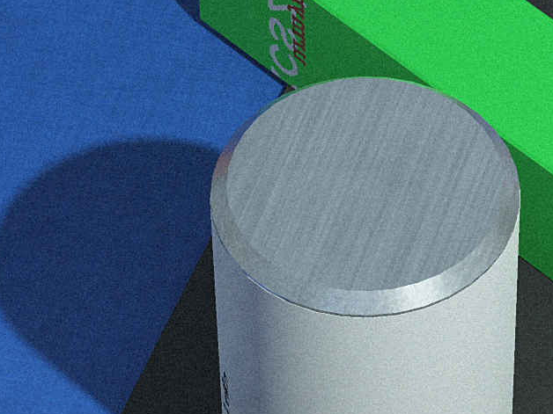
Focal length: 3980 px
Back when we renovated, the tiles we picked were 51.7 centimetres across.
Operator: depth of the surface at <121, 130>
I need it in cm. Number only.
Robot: 110.8
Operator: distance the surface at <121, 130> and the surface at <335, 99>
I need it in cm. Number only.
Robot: 15.5
